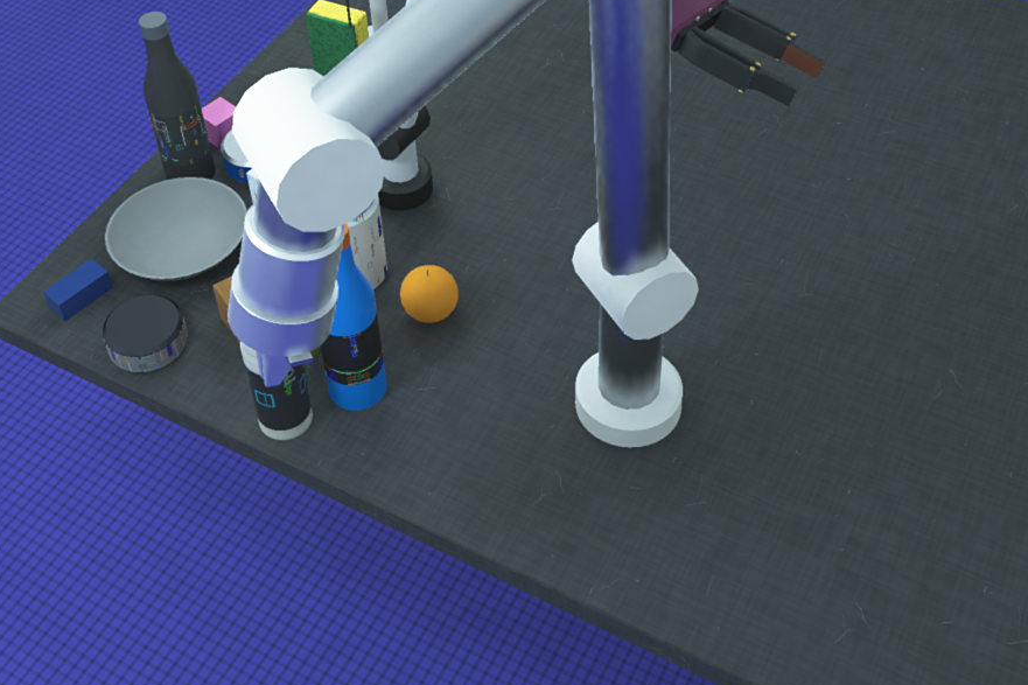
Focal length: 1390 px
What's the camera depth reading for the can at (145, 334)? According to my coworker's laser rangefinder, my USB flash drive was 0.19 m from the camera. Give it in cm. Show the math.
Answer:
Real span ≈ 8.3 cm
Edge pixels: (106, 347), (183, 321)
Span in the image = √((183 − 106)² + (347 − 321)²) = 81 px
Depth = focal length × real span / span in the image = 1390 × 8.3 / 81 = 142.4 cm
